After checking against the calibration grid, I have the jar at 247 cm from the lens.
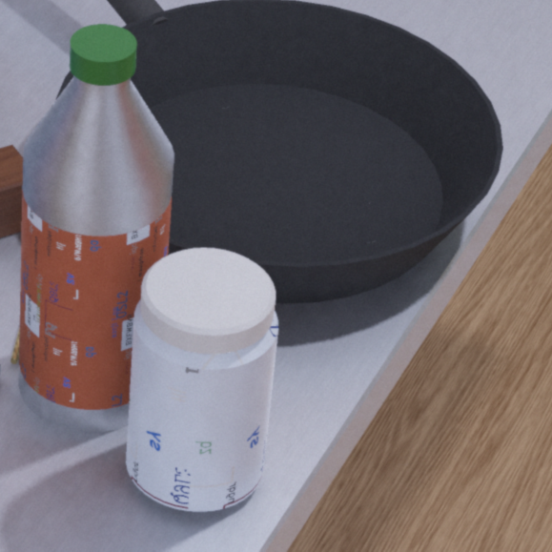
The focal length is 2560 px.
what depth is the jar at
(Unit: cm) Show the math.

Depth = 247.0 cm (as stated)
So the depth is 247.0 cm.
